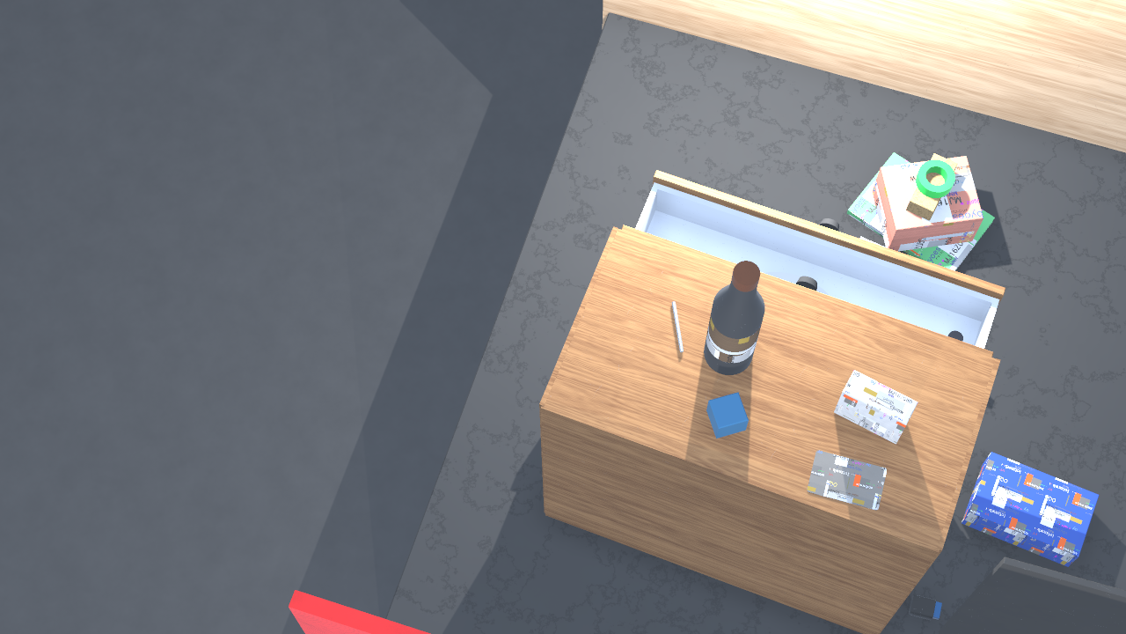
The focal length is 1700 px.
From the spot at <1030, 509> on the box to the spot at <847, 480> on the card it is 0.5 meters.
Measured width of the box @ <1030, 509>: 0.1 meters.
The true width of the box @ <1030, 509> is 0.1 meters.
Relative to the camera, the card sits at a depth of 1.8 meters.
